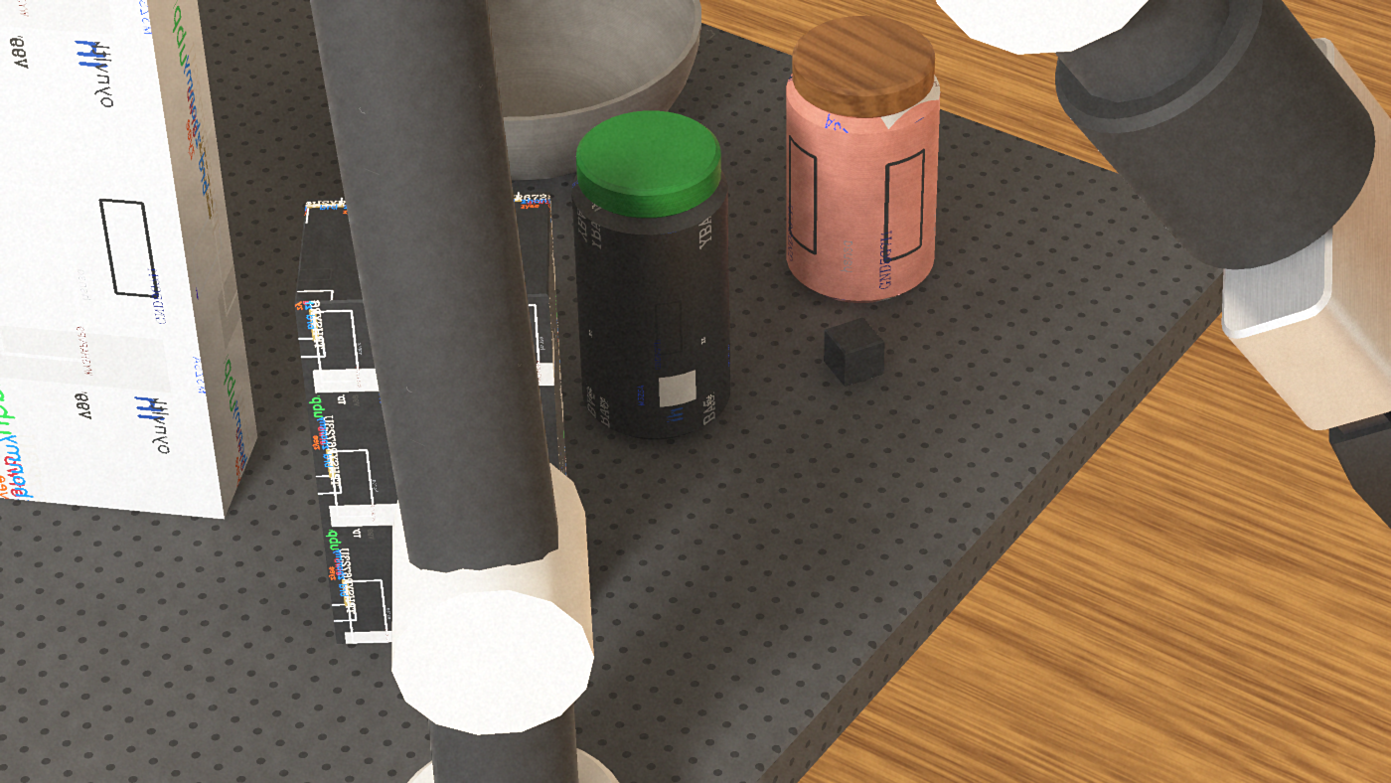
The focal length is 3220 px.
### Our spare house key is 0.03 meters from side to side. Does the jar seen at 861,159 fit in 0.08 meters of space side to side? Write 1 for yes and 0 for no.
1

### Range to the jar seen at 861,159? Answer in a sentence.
Relative to the camera, the jar seen at 861,159 sits at a depth of 1.42 meters.

